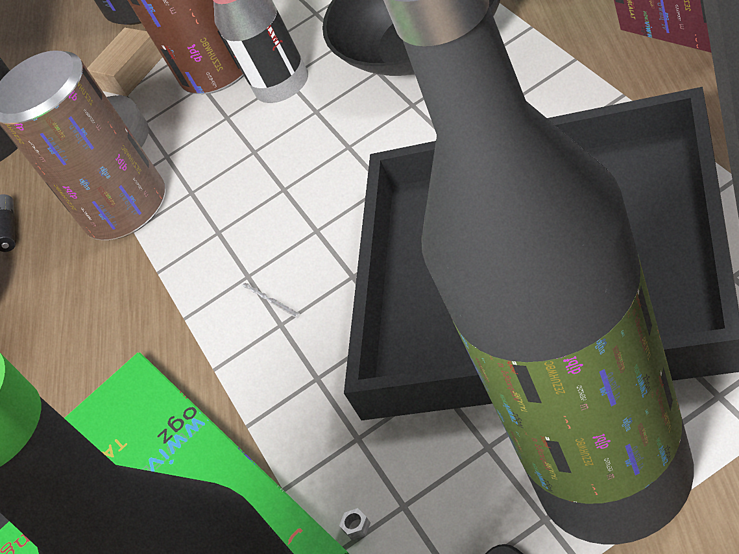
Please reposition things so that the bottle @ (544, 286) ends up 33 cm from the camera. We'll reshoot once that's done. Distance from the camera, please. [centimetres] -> ~39.4cm.
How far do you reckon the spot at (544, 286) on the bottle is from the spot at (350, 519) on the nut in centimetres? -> ~23.6cm.
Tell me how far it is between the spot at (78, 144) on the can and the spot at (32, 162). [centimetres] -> ~3.9cm.
